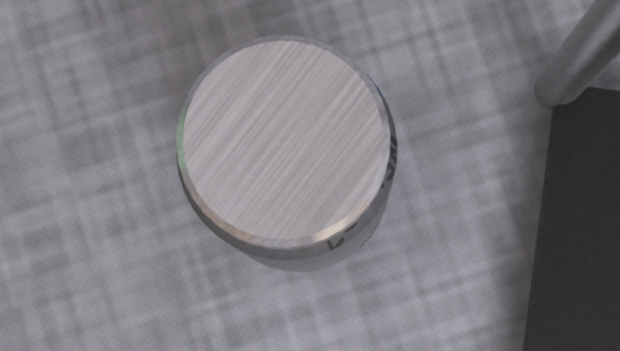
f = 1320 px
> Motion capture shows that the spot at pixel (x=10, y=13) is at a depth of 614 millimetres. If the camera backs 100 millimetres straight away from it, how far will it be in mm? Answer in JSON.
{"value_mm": 714}
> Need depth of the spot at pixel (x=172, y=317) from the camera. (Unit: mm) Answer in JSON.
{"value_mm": 596}
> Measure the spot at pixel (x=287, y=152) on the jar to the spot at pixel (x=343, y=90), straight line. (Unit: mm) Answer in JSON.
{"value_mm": 29}
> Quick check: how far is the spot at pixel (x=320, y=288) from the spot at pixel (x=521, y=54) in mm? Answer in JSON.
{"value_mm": 141}
